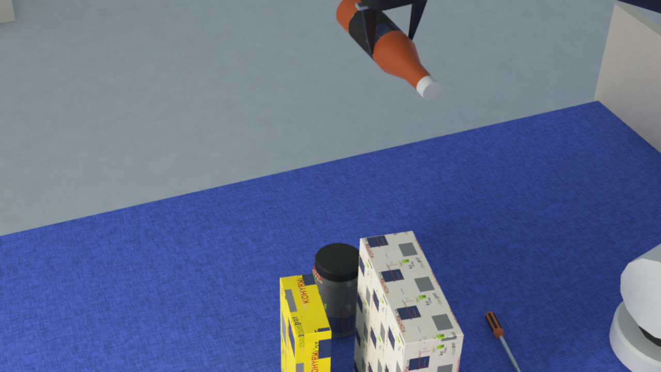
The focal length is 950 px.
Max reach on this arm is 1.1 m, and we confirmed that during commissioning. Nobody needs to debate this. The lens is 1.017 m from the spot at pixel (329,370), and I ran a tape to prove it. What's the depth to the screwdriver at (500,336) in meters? 1.188 m
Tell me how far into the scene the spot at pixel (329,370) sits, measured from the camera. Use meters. 1.017 m
